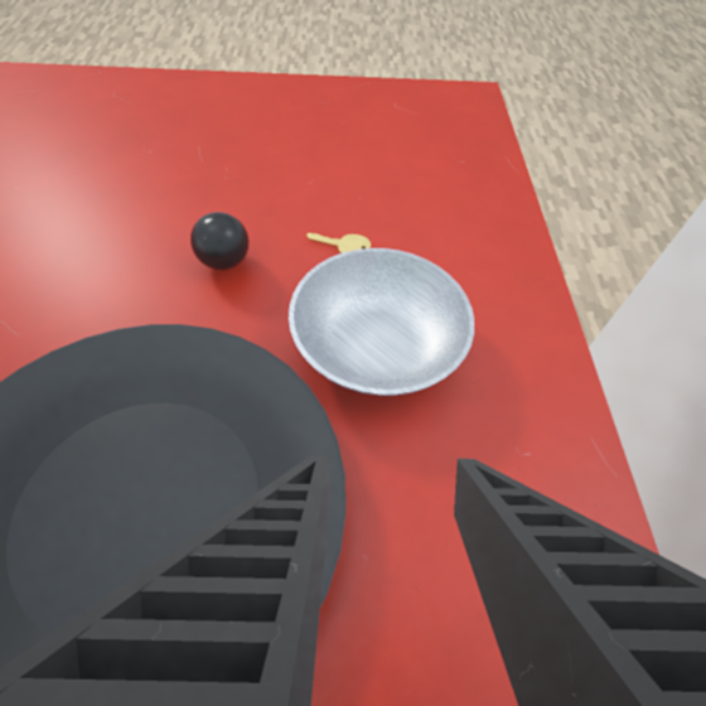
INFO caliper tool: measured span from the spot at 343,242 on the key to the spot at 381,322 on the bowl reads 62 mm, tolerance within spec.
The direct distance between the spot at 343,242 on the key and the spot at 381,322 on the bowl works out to 62 mm.
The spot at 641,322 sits 611 mm from the camera.
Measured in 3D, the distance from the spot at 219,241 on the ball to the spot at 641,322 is 570 mm.
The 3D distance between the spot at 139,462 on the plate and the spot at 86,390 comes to 43 mm.
